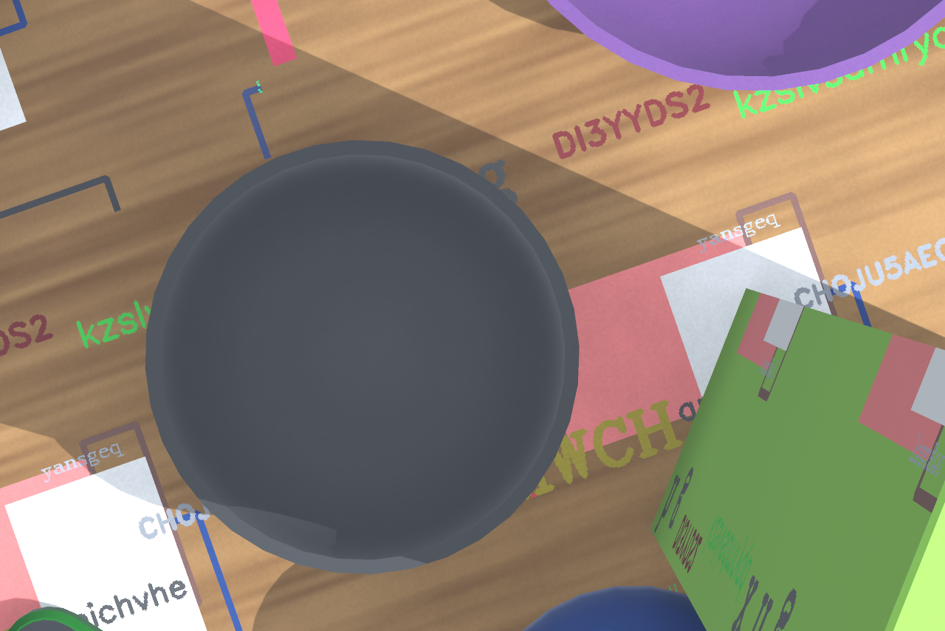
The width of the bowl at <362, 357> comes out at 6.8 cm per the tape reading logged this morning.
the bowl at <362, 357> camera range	46.9 cm
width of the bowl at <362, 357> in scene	6.8 cm
